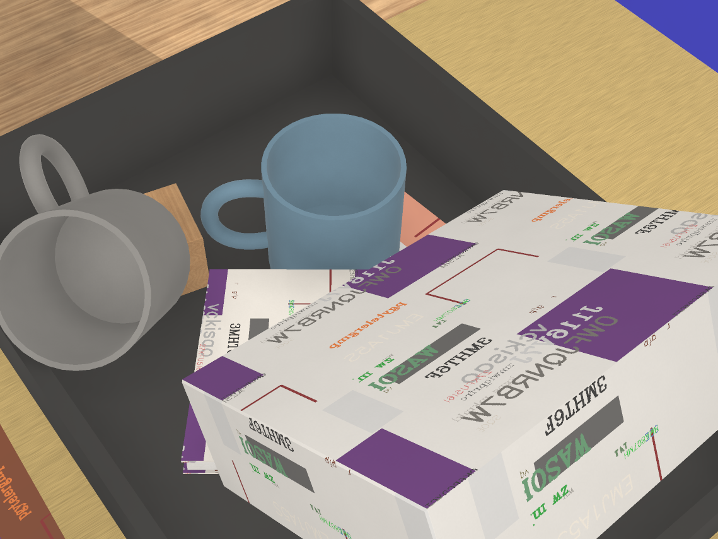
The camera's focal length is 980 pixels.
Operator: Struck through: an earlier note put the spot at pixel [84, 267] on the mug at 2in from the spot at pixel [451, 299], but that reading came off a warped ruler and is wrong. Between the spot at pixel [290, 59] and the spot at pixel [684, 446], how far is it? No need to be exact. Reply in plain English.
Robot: Estimated: 16in.
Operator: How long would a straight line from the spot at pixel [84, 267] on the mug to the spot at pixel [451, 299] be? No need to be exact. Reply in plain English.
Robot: Around 9in, point to point.
